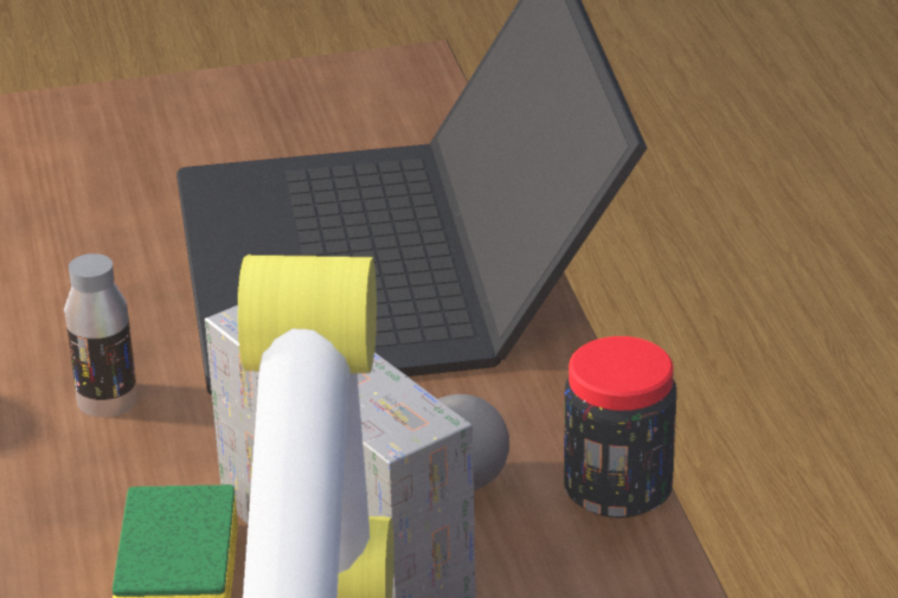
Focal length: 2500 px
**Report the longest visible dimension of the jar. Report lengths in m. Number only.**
0.12

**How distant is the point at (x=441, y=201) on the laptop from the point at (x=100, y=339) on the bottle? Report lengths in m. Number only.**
0.36

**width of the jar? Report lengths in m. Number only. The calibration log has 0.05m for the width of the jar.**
0.05

